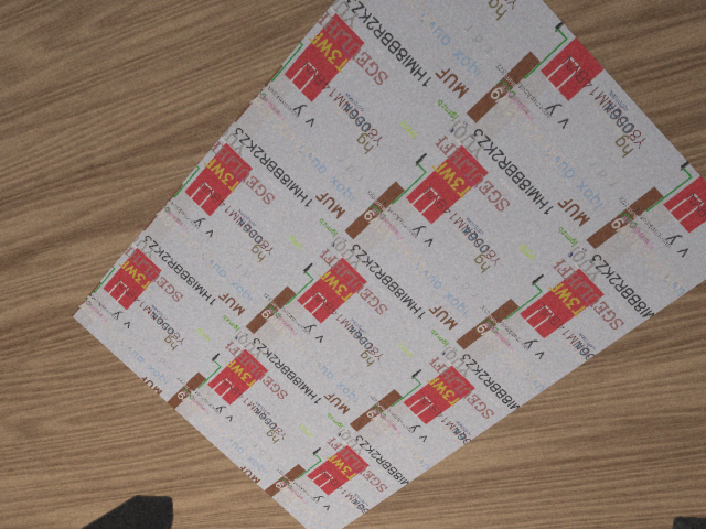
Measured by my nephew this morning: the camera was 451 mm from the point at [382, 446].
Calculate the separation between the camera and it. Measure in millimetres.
451 millimetres
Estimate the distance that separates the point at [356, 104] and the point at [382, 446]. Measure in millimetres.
~257 millimetres
